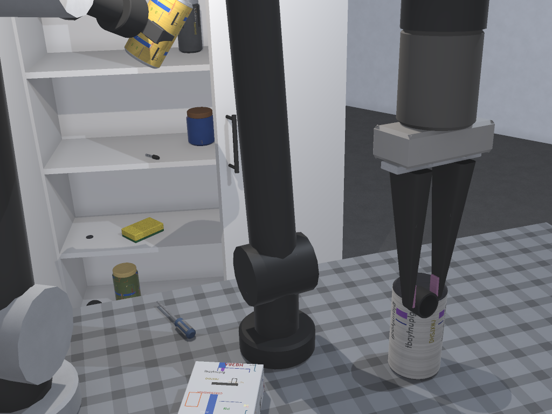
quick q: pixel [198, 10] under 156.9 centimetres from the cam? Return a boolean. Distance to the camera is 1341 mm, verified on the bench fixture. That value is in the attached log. true
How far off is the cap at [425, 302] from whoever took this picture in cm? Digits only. 41.7
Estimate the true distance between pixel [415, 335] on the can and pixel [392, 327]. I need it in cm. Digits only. 2.7
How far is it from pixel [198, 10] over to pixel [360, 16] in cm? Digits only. 175.8
